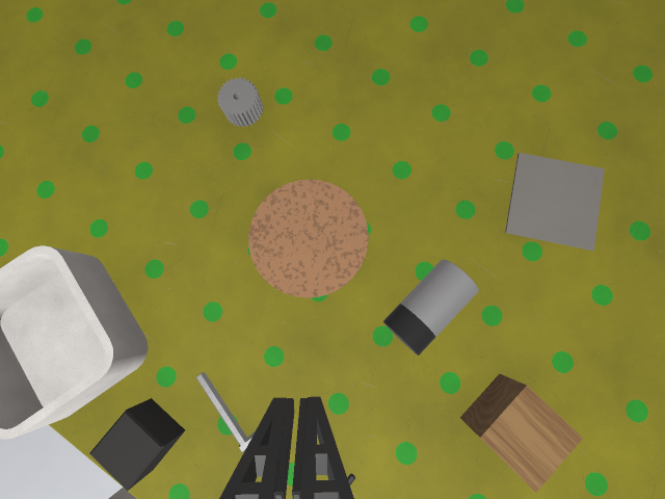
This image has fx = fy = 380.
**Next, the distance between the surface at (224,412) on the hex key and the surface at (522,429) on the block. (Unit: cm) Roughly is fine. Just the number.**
19

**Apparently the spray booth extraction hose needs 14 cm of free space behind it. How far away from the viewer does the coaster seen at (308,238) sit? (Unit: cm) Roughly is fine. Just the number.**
29

